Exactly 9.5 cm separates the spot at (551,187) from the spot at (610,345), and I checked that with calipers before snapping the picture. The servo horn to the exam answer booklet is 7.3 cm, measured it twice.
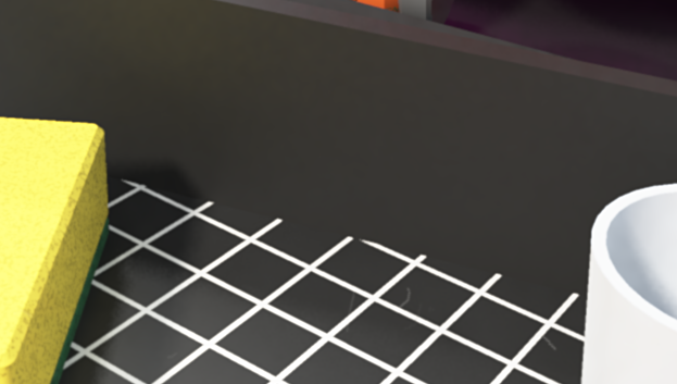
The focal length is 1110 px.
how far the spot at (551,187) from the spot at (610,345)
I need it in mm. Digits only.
95
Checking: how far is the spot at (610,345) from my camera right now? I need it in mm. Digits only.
211
